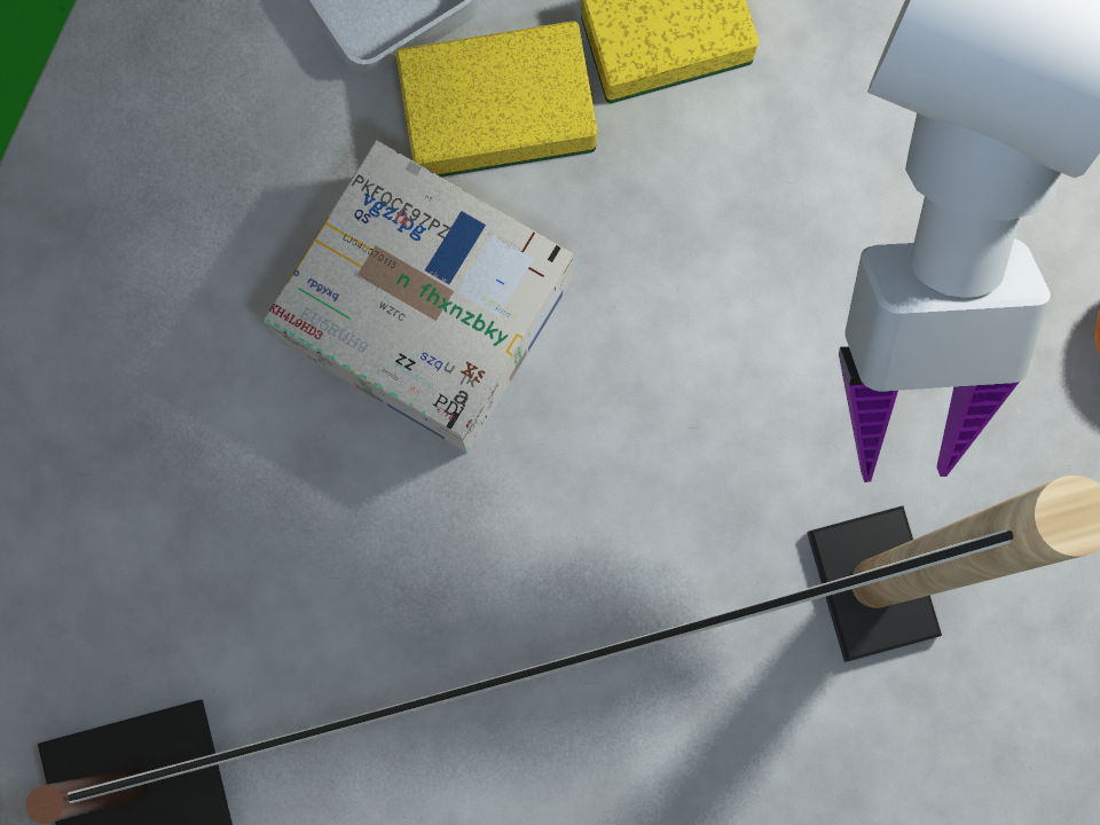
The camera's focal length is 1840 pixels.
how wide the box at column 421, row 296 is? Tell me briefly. 6 in wide.
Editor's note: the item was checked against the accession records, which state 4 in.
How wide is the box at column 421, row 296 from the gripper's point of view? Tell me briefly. The answer is 4 in.
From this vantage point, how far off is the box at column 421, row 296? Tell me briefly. The depth is 30 in.
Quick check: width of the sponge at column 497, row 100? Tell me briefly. 3 in wide.
